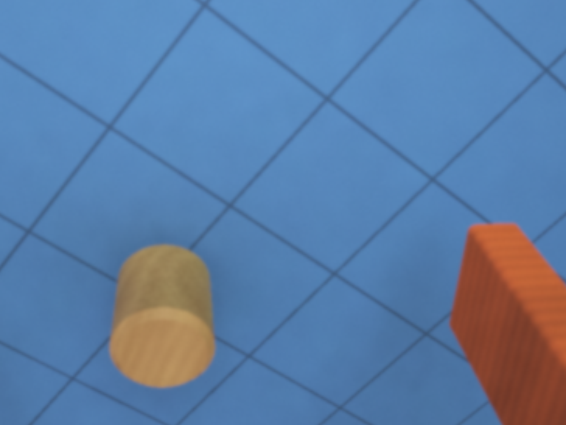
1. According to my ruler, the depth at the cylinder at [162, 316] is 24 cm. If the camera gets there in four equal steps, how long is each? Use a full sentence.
Going by the figure you gave, it's 6 cm.
